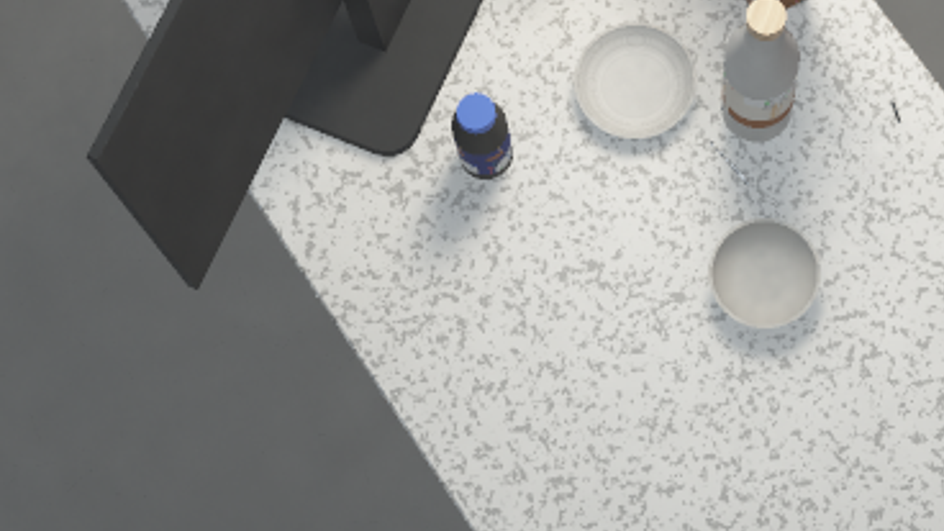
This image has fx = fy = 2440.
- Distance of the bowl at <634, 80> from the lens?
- 2.1 meters.
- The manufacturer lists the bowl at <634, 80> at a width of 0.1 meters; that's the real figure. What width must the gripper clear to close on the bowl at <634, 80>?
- 0.1 meters.
